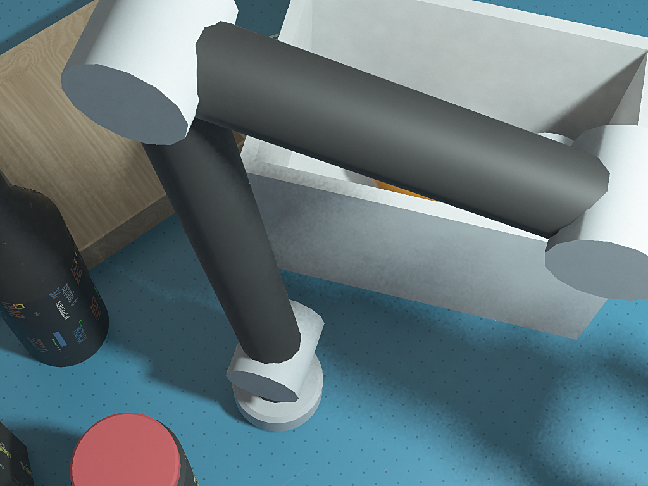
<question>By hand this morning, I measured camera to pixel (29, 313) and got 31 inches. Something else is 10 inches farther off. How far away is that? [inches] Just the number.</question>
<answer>41</answer>
